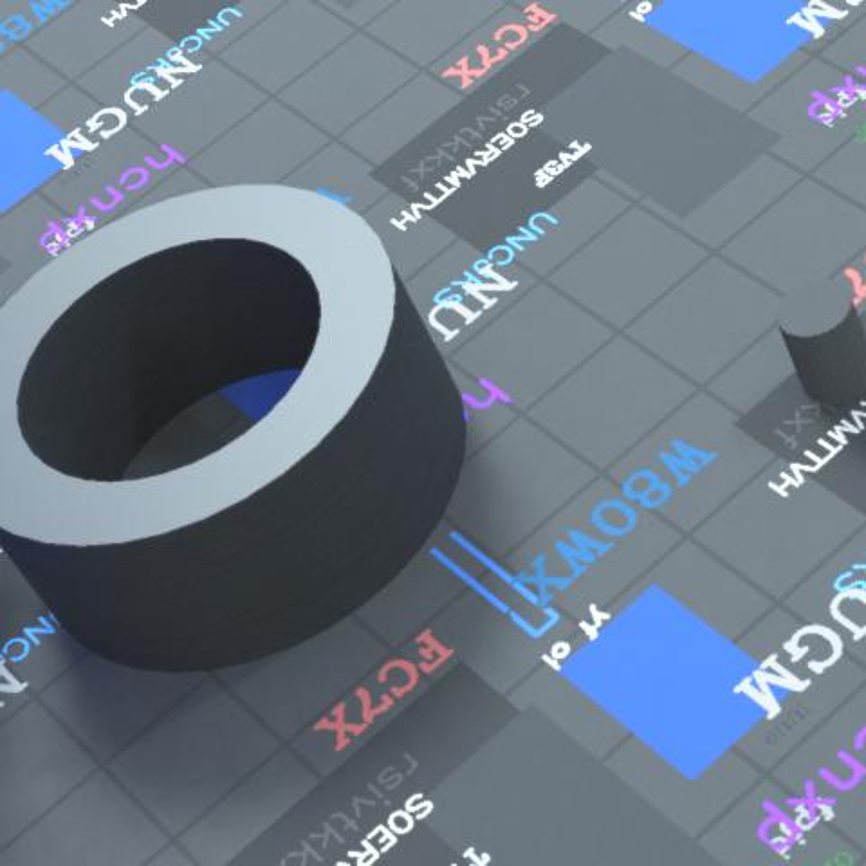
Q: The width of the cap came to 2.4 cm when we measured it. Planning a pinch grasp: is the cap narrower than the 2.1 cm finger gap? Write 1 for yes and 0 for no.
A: 0
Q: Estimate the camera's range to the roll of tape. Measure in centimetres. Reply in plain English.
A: The camera is 86.1 cm from the roll of tape.
